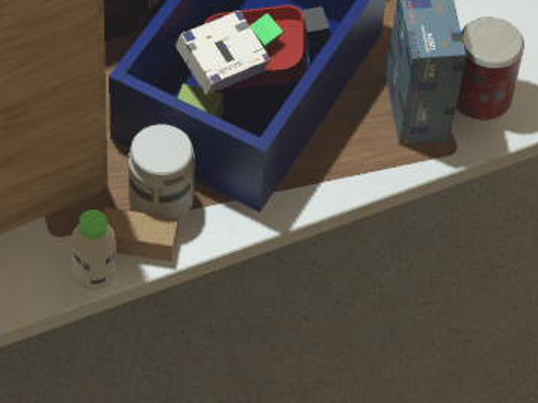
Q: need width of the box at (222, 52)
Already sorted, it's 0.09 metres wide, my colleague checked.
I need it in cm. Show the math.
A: True size ≈ 9.0 cm (as stated)
Answer: 9.0 cm
